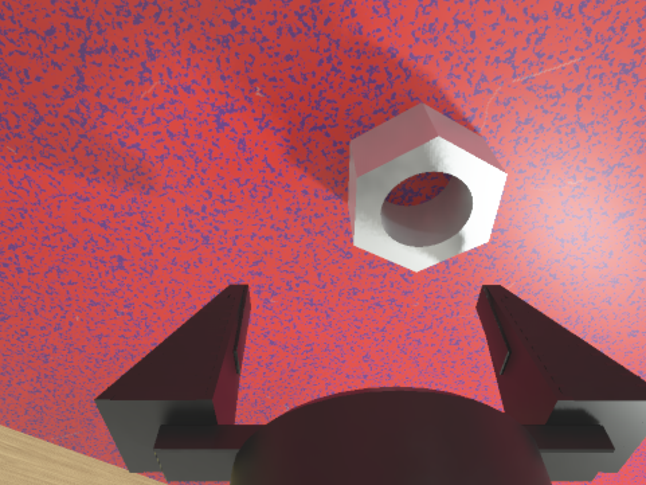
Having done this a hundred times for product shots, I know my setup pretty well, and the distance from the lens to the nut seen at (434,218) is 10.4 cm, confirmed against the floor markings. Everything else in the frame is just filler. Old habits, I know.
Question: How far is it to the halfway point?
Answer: 5.2 cm.

